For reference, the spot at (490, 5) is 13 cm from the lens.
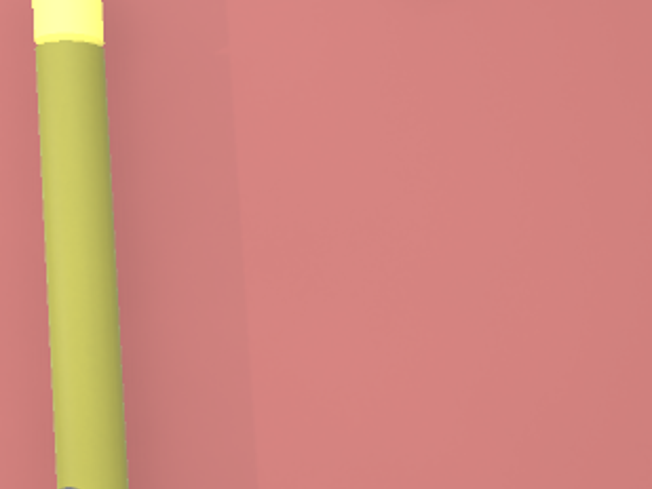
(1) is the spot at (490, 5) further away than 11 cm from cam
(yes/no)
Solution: Yes
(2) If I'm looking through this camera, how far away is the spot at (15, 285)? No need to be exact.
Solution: About 12 cm
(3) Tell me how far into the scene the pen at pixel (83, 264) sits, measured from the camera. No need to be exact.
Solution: About 11 cm
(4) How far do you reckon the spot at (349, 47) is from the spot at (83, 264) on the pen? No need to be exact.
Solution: About 5 cm
